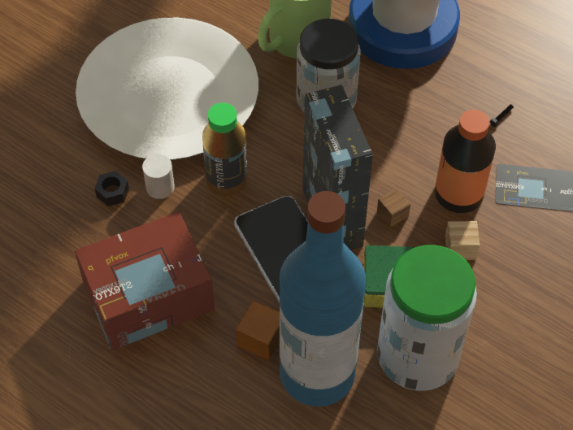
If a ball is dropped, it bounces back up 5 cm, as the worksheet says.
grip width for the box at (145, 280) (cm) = 11.6
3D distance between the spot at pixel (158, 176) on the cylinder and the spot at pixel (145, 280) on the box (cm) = 14.3
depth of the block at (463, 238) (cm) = 126
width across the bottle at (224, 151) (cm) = 4.5
